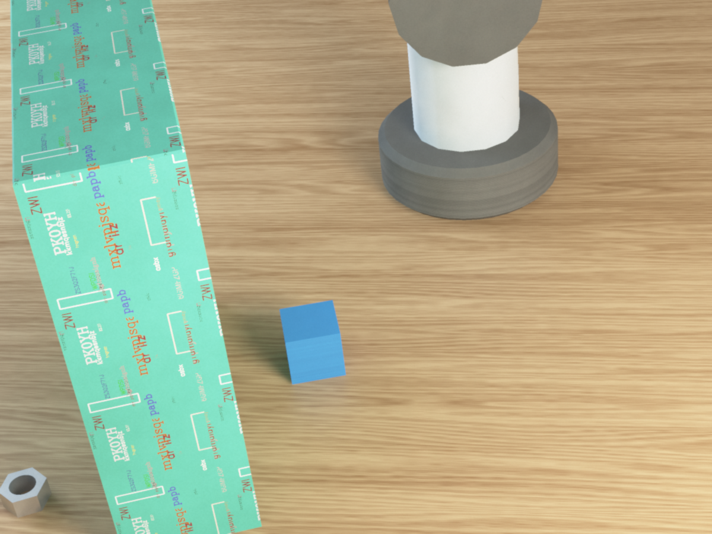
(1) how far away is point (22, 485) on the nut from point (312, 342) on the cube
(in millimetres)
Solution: 151 mm
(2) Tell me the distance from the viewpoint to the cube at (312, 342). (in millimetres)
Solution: 641 mm
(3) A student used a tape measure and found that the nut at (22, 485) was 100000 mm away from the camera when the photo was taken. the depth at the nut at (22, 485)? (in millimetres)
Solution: 100000 mm can't be right. It looks like about 610 mm.
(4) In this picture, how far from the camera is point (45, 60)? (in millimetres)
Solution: 531 mm
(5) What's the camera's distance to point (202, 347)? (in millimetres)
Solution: 516 mm
